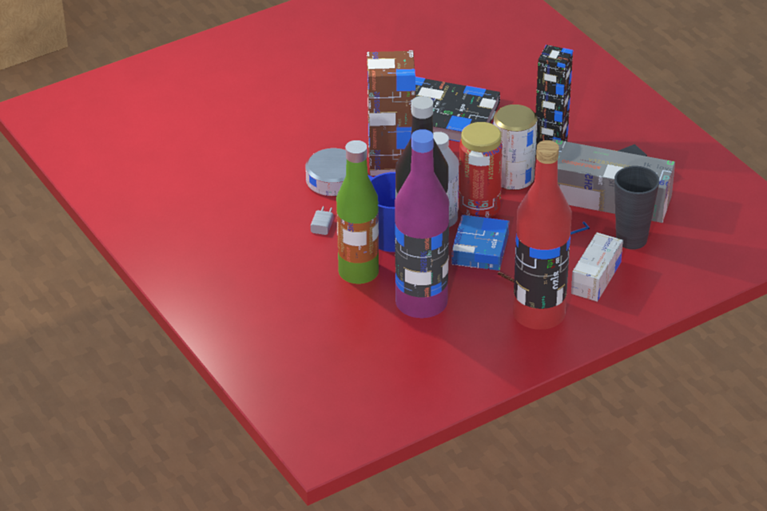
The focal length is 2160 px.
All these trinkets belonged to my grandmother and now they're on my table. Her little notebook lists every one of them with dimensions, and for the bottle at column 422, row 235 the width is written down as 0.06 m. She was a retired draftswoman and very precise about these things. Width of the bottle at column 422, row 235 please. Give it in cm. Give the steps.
True size ≈ 6.0 cm (given)
Answer: 6.0 cm
